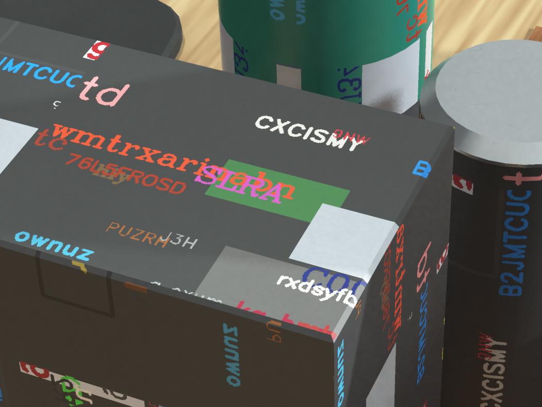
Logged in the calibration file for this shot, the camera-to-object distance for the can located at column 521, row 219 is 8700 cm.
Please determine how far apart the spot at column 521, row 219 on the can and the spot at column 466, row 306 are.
Approx. 3.8 cm.

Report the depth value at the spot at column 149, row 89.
Approx. 31.5 cm.

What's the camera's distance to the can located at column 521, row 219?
About 45 cm, going by the photo. Is 8700 cm a typo?

